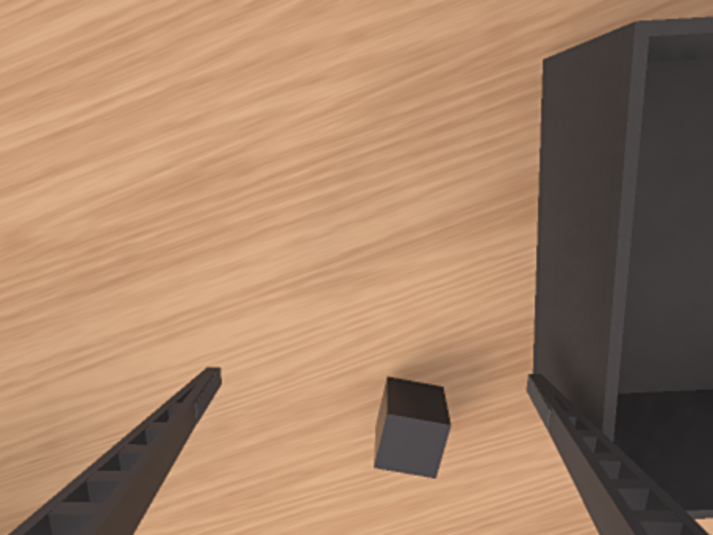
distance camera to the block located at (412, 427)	16 cm
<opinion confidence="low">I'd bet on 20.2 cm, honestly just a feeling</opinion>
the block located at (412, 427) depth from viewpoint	16 cm
